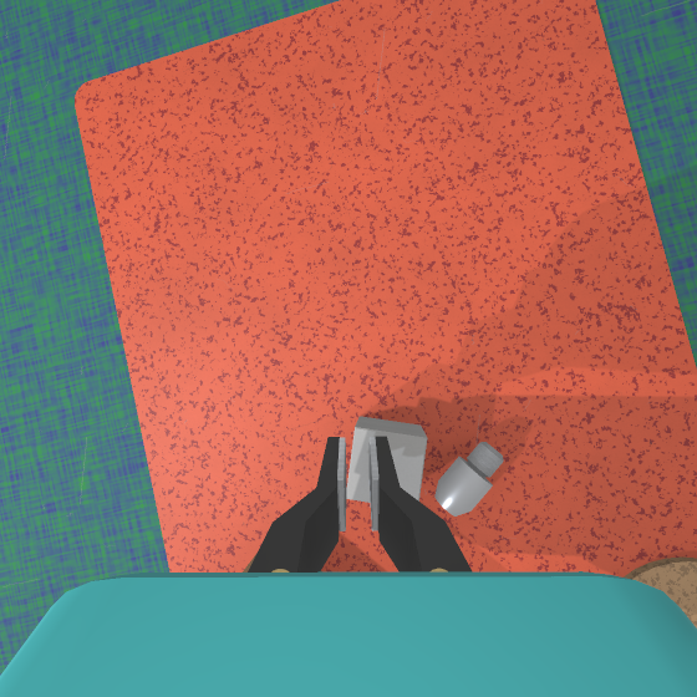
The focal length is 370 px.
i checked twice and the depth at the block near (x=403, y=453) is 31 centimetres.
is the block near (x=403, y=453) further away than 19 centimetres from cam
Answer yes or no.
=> yes
